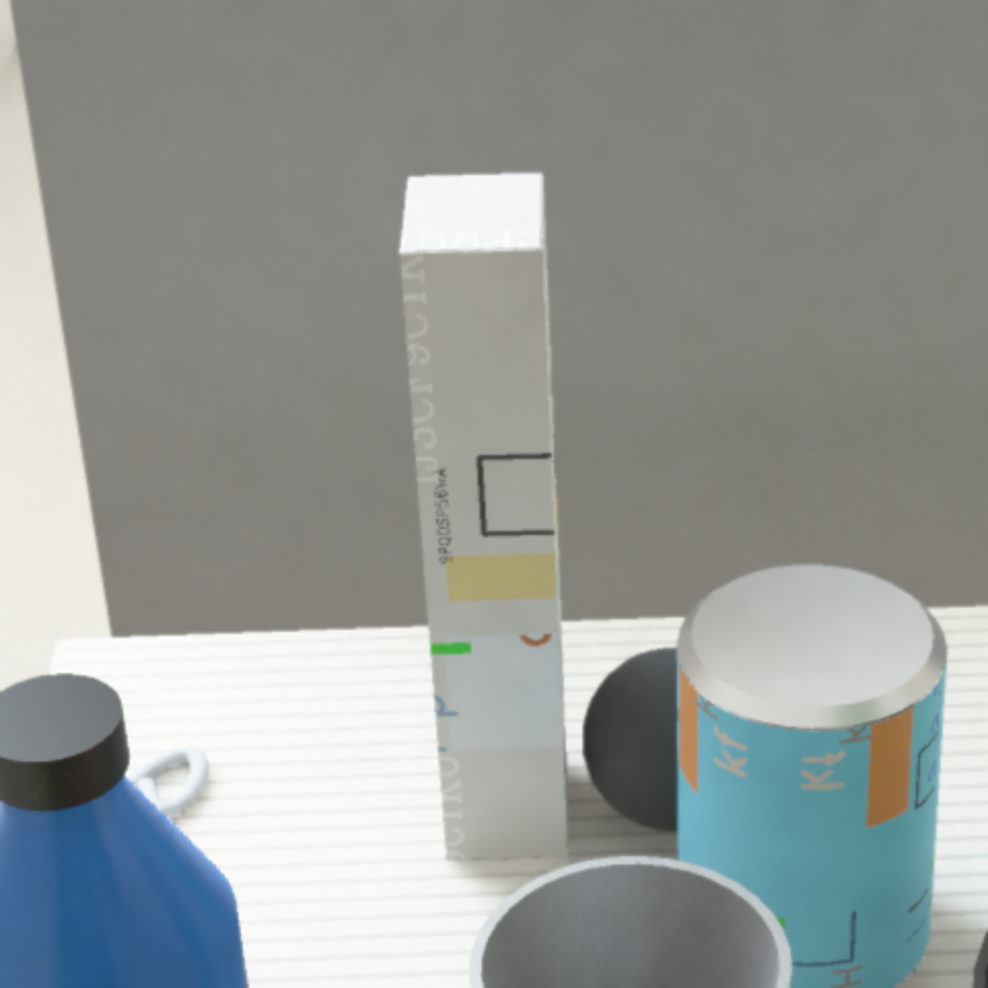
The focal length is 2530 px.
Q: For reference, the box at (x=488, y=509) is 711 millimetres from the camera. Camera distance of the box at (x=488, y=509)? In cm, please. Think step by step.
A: Distance ≈ 71.1 cm, as given
No estimate is needed, so the answer is 71.1 cm.
